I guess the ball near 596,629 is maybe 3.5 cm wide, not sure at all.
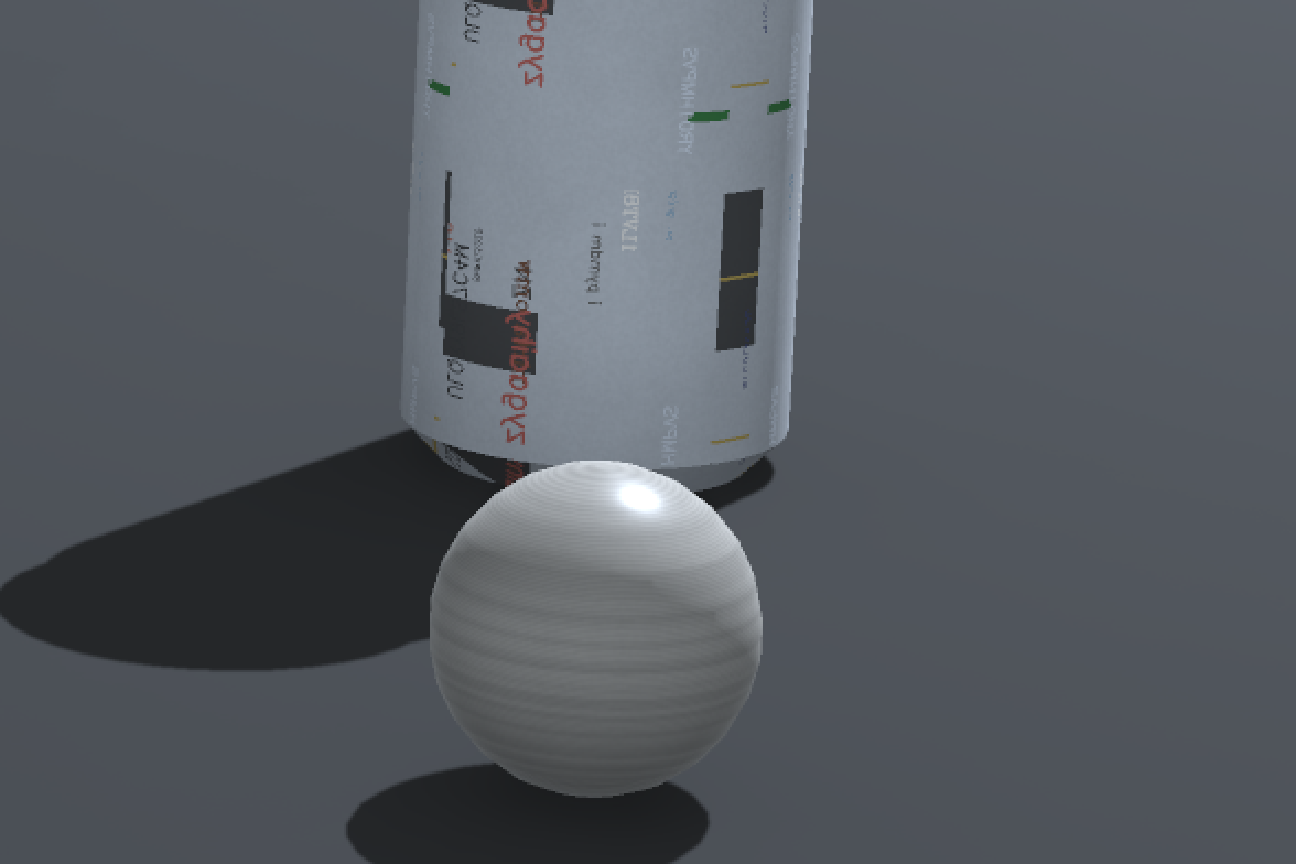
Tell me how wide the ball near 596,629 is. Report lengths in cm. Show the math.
Distance from the camera ≈ 77.9 cm
Opposite edges: (477, 746), (713, 511)
Size in the image = √((713 - 477)² + (746 - 511)²) = 333 px
Focal length ≈ 6160 px
Physical size = distance from the camera × size in the image / focal length = 77.9 × 333 / 6160 = 4.2 cm
